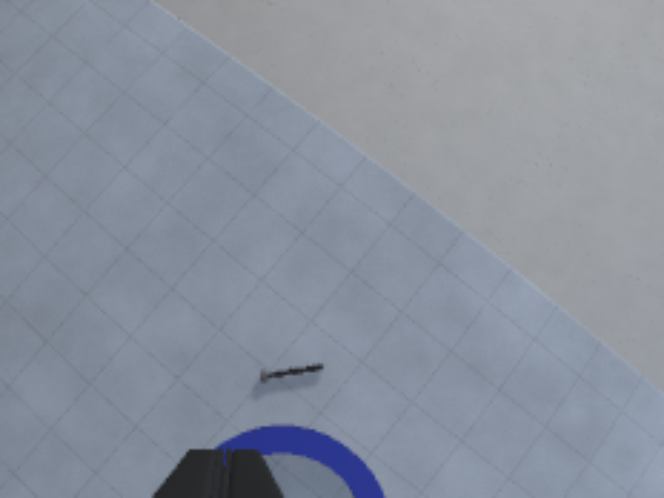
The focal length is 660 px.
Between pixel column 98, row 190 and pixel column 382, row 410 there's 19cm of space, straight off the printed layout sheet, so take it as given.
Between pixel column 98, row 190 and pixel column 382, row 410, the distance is 19cm.
